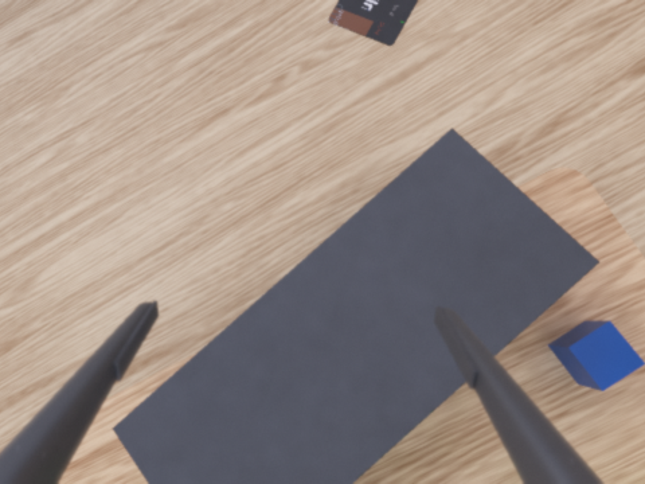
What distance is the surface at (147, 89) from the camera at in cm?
Its depth is about 32.4 centimeters.
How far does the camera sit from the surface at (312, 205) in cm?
Somewhere near 29.6 centimeters.
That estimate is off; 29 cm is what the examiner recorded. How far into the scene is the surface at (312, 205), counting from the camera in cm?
It's 29 centimeters.
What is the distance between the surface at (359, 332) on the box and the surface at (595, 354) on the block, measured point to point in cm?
It comes to 13 centimeters.
